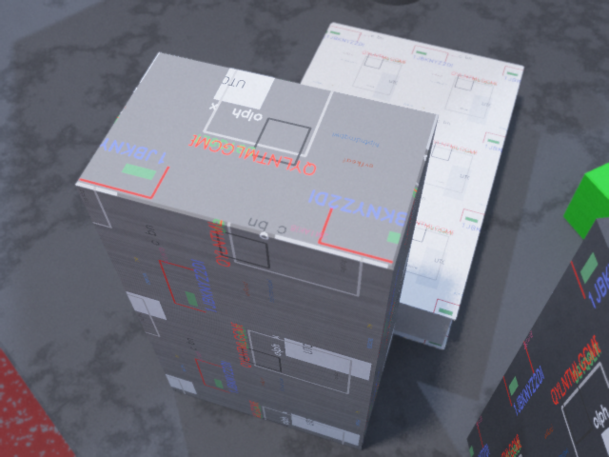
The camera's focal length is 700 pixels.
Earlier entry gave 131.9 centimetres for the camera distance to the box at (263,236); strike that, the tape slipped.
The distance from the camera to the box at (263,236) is 19.5 centimetres.
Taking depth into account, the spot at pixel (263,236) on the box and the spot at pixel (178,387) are 17 centimetres apart.
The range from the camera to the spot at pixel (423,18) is 49.7 centimetres.
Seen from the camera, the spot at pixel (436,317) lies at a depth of 33.5 centimetres.
